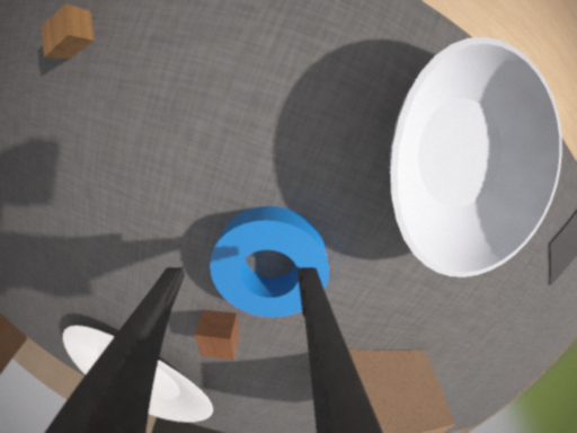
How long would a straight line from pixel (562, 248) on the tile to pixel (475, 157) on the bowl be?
0.18m
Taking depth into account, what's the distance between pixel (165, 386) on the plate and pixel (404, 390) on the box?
0.24m
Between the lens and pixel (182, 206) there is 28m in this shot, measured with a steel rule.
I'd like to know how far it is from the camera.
28m can't be right. It looks like about 0.14m.
